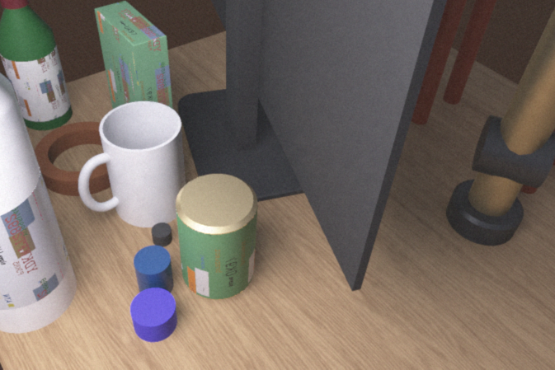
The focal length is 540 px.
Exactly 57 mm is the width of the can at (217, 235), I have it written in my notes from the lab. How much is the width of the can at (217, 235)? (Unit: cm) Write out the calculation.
Physical size ~ 5.7 cm (given)
No estimate is needed, so the answer is 5.7 cm.
